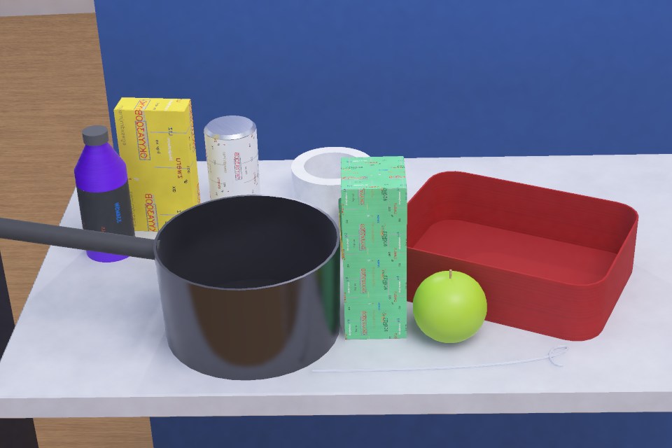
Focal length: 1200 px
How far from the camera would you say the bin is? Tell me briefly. That's 1.47m.
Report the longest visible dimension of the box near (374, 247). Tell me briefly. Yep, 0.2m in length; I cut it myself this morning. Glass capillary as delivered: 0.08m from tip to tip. The stated value is 0.2m.
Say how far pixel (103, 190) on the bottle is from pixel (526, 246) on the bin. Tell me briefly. It comes to 0.51m.
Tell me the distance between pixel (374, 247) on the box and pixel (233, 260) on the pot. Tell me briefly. I get 0.22m.
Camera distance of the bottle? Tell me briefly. The depth is 1.42m.
